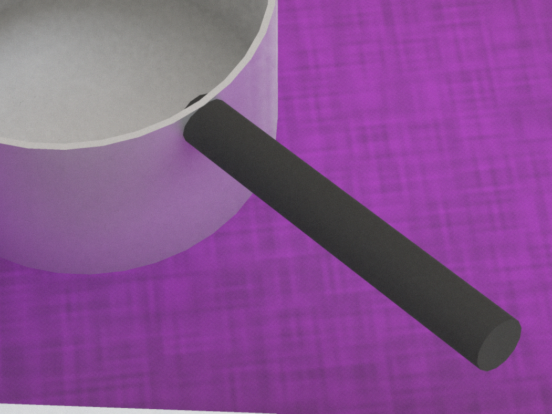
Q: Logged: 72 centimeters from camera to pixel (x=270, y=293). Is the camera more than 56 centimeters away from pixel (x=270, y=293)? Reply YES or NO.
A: YES.
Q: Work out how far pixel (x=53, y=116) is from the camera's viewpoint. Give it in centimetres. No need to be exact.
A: About 76 centimeters.
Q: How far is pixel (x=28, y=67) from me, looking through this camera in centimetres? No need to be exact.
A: About 78 centimeters.
